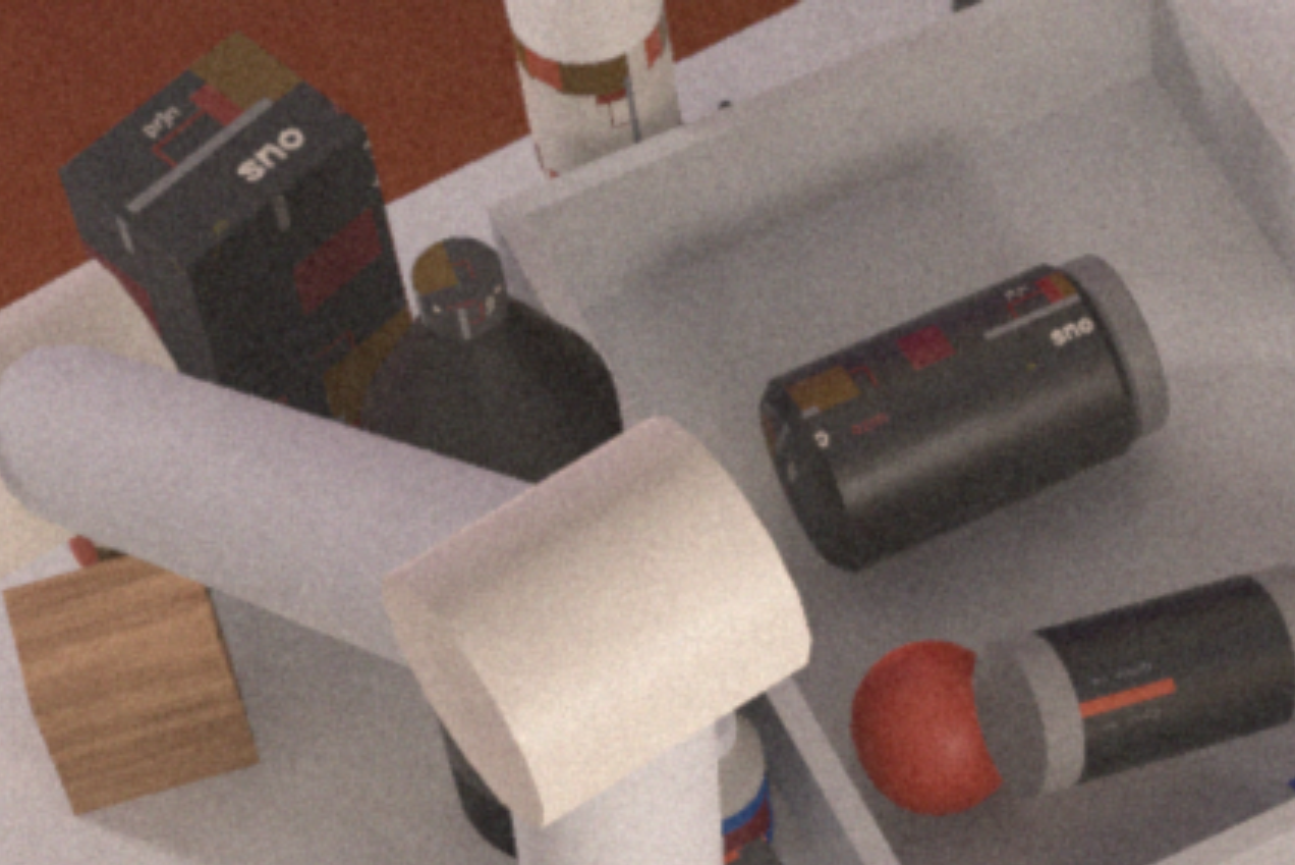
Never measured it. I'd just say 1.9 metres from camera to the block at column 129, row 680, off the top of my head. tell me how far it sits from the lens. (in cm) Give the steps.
Actual size ≈ 7.3 cm
Edge pixels: (33, 704), (226, 649)
Size in pixels = √((226 - 33)² + (704 - 649)²) = 201 px
Focal length ≈ 4640 px
Depth = focal length × actual size / size in pixels = 4640 × 7.3 / 201 = 168.5 cm
